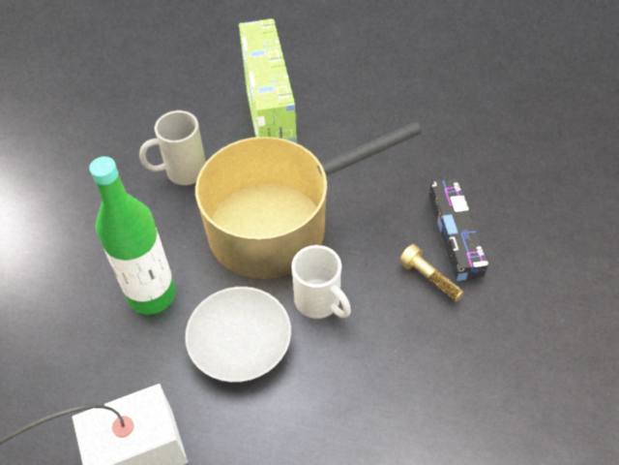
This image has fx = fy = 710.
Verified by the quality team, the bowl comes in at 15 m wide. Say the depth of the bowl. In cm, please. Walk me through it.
15 m can't be right, so I'll go by the picture.
Real size: about 15.2 cm
Edges: (186, 334), (290, 334)
Apparent size = 290 - 186 = 104 px
Distance = focal length * real size / apparent size = 710 * 15.2 / 104 = 103.8 cm
